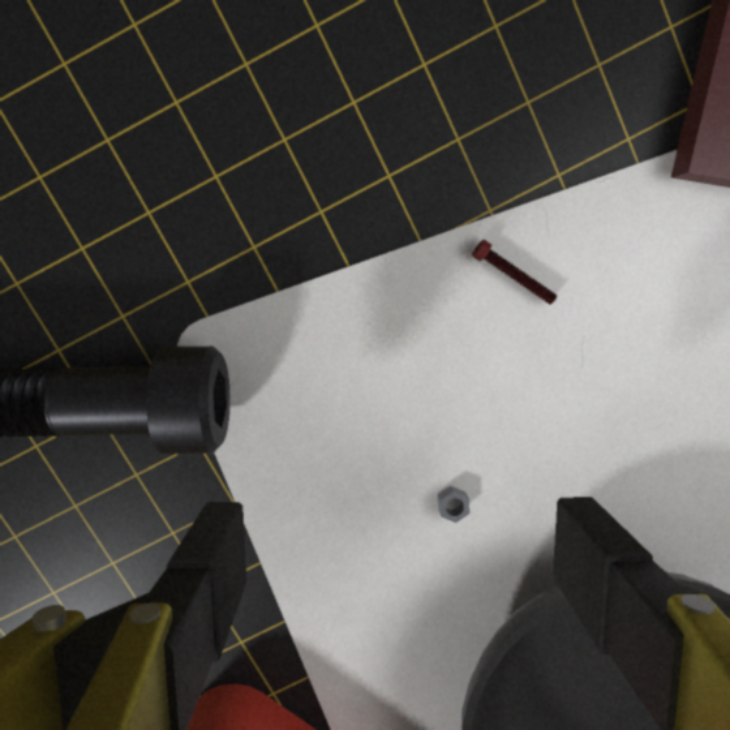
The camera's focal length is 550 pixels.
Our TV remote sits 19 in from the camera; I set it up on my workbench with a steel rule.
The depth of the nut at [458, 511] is 7 in.
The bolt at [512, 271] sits 7 in from the camera.
